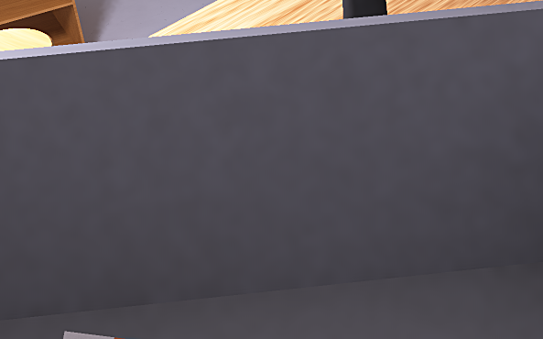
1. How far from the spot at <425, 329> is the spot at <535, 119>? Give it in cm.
16.8 centimetres
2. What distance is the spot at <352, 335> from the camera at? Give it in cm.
78.8 centimetres
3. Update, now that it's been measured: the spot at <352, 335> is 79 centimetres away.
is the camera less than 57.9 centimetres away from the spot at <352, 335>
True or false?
False
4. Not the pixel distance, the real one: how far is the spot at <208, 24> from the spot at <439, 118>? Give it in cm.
47.6 centimetres
